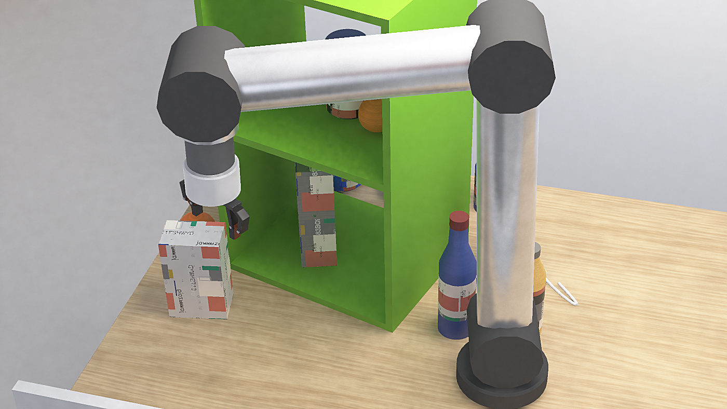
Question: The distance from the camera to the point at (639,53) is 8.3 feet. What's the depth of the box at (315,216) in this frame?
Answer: Depth: 6.9 feet.

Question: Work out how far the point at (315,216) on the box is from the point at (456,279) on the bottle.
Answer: I get 0.9 feet.

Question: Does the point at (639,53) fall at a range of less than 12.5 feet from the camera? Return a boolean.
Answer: True

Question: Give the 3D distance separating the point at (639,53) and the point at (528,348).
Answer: I get 3 feet.

